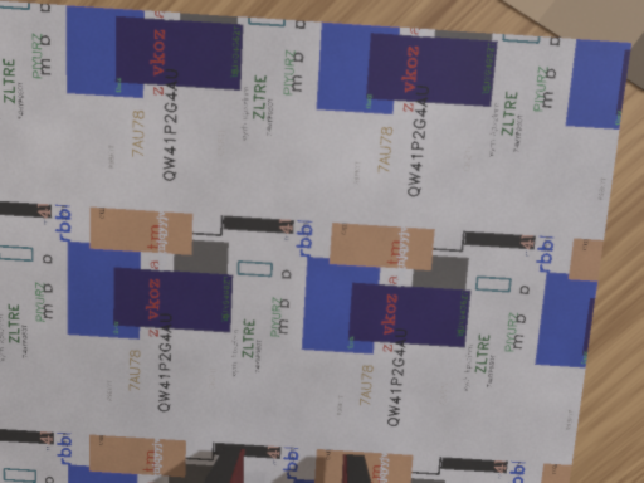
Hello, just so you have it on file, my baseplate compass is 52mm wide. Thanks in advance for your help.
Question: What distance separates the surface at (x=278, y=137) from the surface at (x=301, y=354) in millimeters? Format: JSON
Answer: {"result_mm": 74}

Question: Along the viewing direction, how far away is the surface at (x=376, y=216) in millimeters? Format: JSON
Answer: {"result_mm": 156}

